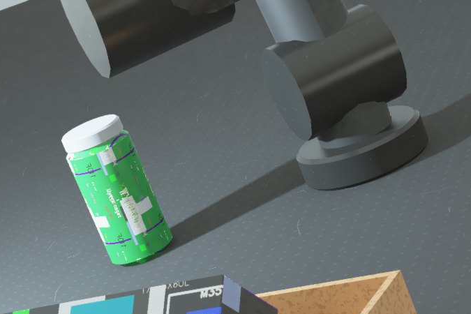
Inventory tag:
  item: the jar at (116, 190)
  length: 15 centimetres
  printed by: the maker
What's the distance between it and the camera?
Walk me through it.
True size ≈ 15.0 cm (your figure)
Edges: (87, 121), (146, 260)
Size in pixels = √((146 − 87)² + (260 − 121)²) = 151 px
Focal length ≈ 1570 px
Depth = focal length × true size ÷ size in pixels = 1570 × 15.0 ÷ 151 = 156.0 cm
